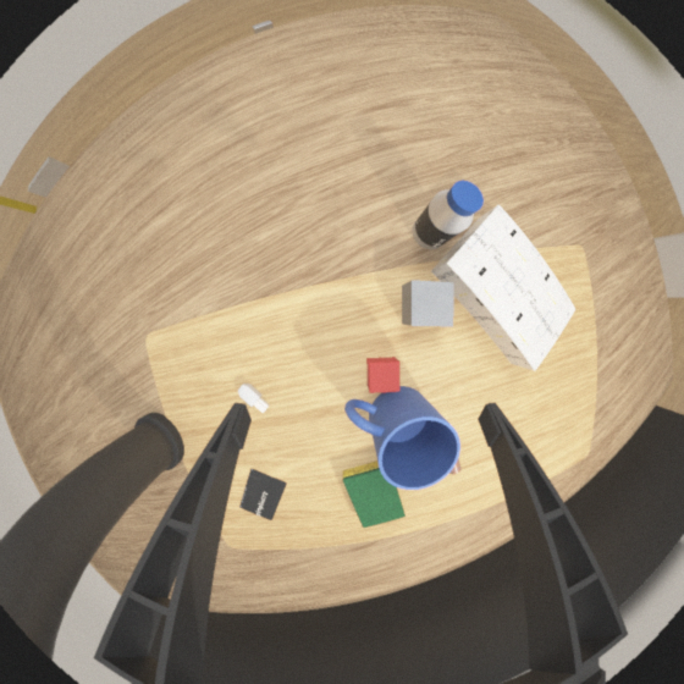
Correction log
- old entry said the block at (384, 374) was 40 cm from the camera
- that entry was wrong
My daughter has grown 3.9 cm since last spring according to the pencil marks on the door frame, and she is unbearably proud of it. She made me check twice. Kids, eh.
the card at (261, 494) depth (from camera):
33 cm
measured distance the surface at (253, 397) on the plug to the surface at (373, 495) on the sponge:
19.5 cm
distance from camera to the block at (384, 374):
27.8 cm
